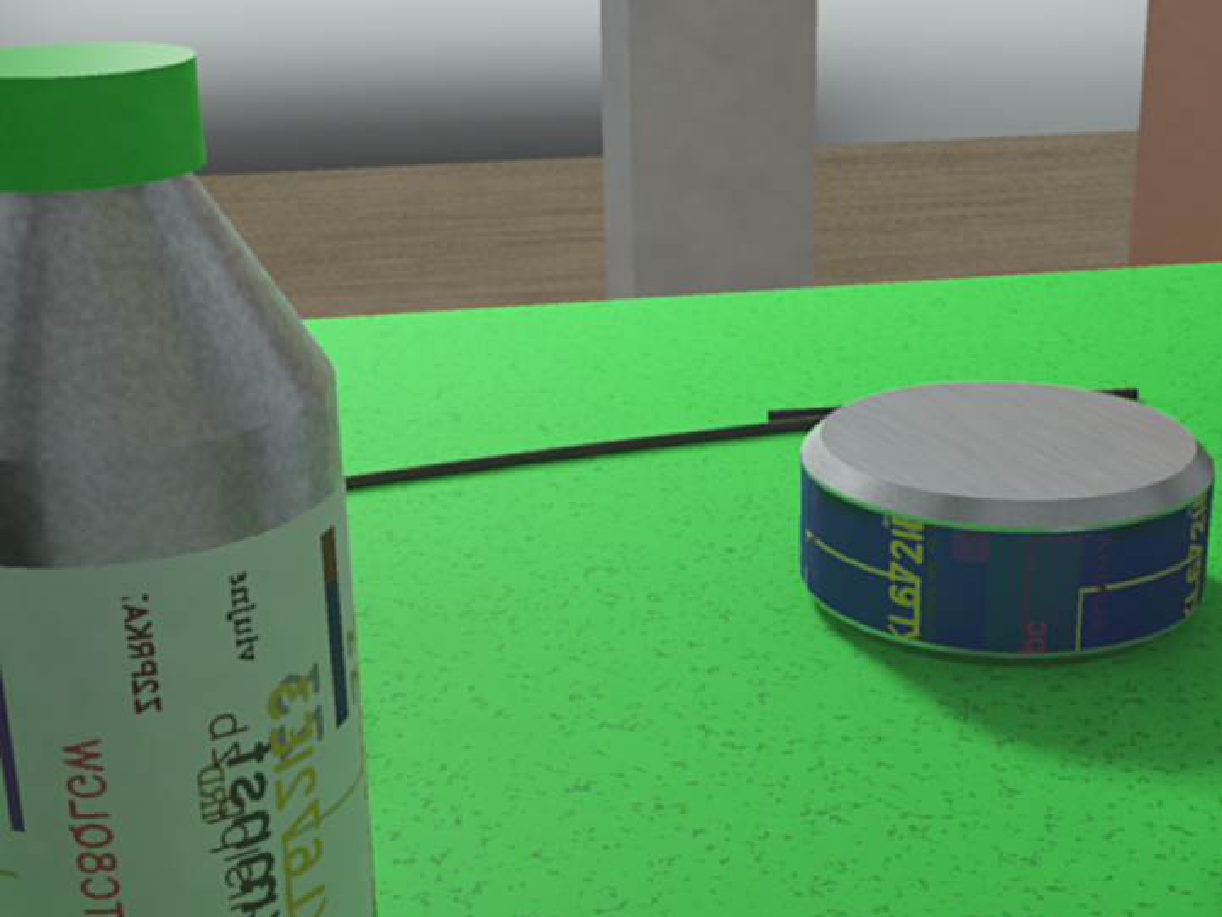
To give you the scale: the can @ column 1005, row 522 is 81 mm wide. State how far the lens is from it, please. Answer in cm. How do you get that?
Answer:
Actual size ≈ 8.1 cm (as stated)
Opposite edges: (801, 521), (1209, 527)
Size in the image = √((1209 − 801)² + (527 − 521)²) = 408 px
Focal length ≈ 1950 px
Depth = focal length × actual size / size in the image = 1950 × 8.1 / 408 = 38.7 cm
